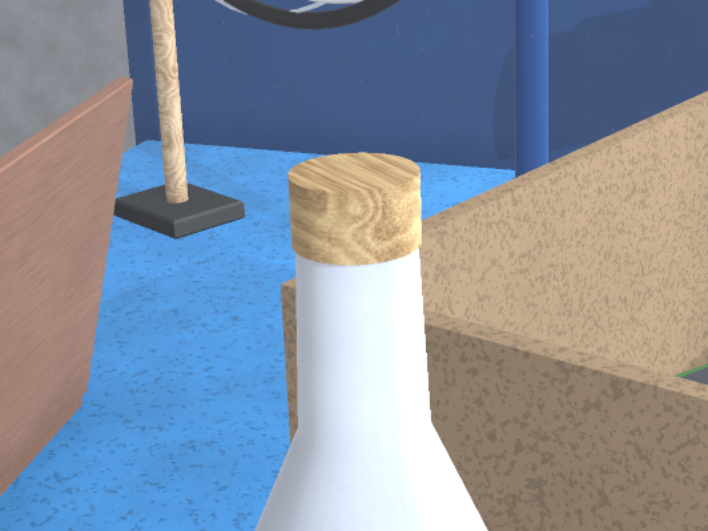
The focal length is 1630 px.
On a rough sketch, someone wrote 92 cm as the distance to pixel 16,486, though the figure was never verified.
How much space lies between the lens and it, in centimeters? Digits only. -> 88
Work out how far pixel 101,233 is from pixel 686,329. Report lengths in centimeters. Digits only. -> 34.3
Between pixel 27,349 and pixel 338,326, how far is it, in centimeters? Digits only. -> 50.7
